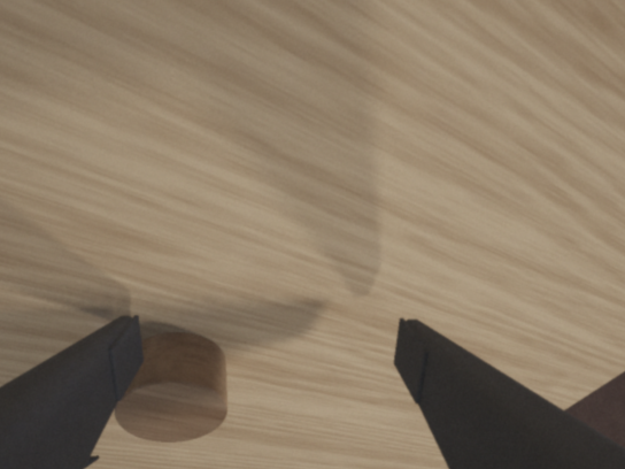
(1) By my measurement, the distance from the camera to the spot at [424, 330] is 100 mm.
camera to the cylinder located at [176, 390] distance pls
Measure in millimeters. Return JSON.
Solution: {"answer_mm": 105}
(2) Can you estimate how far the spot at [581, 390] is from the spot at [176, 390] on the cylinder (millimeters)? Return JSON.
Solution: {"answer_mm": 206}
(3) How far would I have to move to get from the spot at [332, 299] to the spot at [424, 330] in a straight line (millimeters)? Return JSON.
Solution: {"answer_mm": 35}
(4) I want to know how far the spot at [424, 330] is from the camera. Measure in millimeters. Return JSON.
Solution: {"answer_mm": 100}
